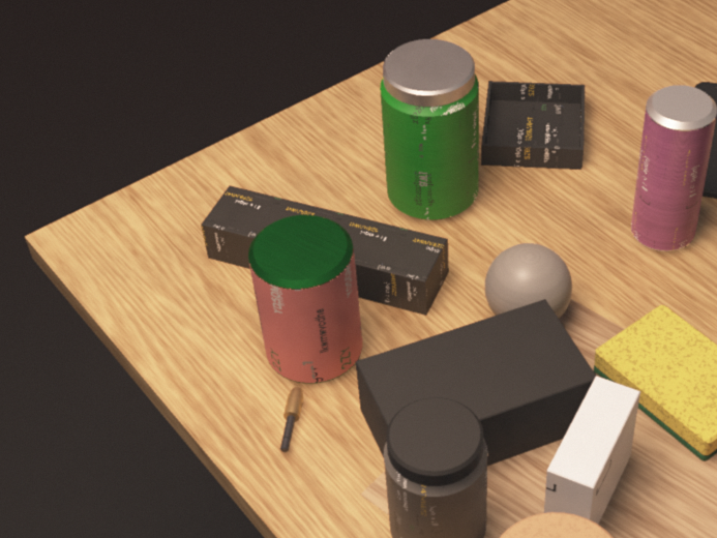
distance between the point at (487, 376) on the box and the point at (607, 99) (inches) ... 15.8
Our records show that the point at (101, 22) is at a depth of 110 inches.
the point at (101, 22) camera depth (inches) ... 110
